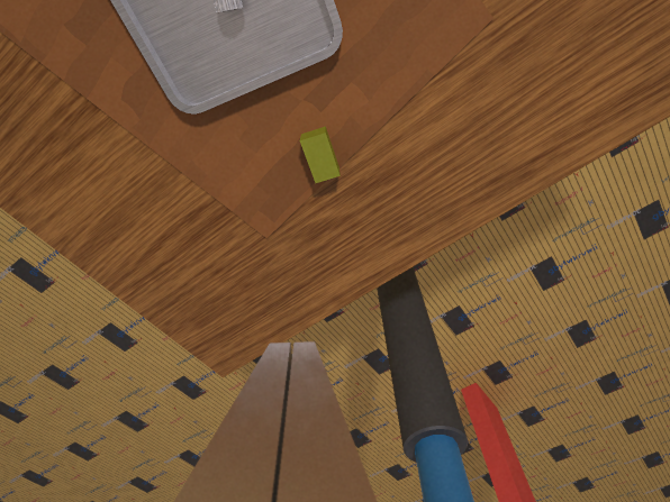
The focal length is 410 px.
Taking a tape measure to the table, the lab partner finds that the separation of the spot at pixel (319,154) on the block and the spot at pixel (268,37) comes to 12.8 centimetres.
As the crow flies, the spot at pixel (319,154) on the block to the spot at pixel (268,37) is 12.8 centimetres.
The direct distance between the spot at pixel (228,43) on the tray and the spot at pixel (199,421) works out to 254.1 centimetres.
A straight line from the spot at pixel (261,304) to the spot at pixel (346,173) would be 23.9 centimetres long.
